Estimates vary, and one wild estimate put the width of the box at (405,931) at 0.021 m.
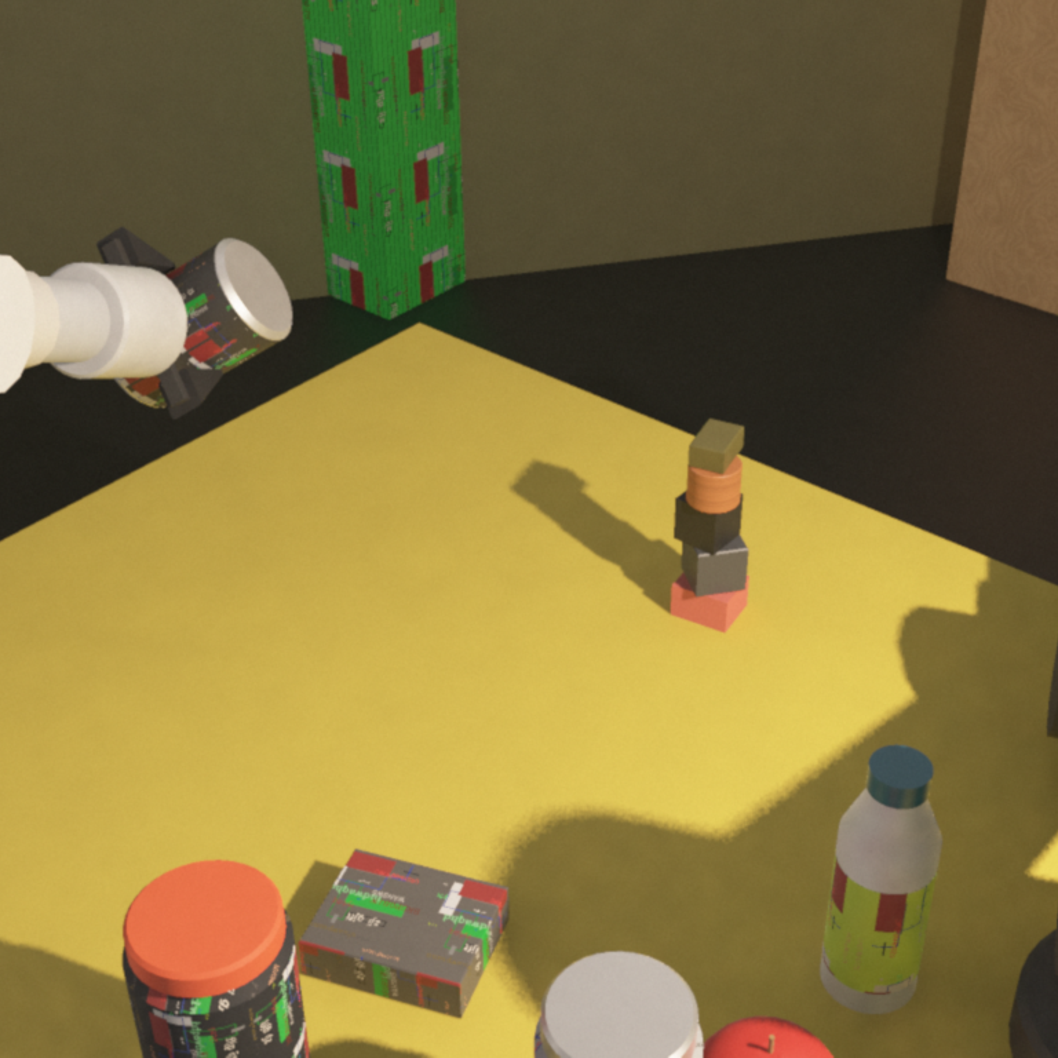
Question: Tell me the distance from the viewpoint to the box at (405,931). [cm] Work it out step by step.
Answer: Real span ≈ 9.3 cm
Edges: (319, 907), (490, 954)
Span in pixels = √((490 - 319)² + (954 - 907)²) = 177 px
Focal length ≈ 1660 px
Distance from the camera = focal length · real span / span in pixels = 1660 · 9.3 / 177 = 87.2 cm
